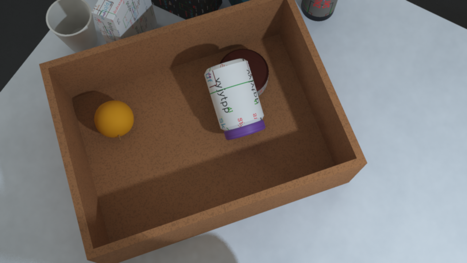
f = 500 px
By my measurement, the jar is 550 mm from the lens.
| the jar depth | 550 mm |
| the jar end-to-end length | 83 mm |
